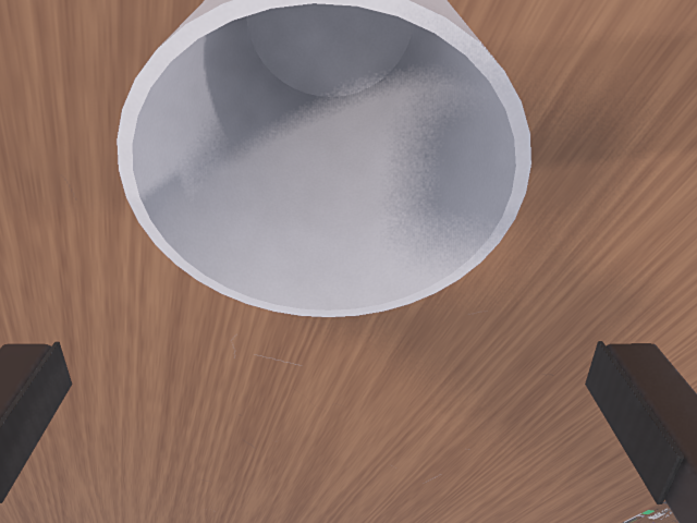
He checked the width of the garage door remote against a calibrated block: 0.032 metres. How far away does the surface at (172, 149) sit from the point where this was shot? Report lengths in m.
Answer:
approx. 0.133 metres
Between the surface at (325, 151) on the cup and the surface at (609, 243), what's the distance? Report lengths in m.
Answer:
approx. 0.154 metres
